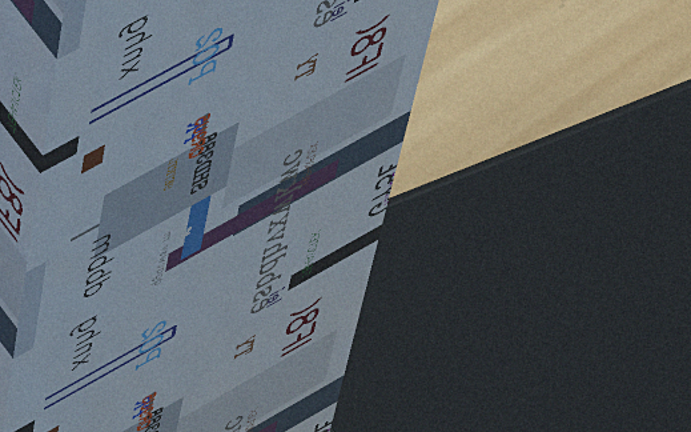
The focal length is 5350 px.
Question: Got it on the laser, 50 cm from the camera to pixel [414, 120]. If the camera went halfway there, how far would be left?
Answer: 25 cm

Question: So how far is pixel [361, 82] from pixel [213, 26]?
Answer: 2.6 cm

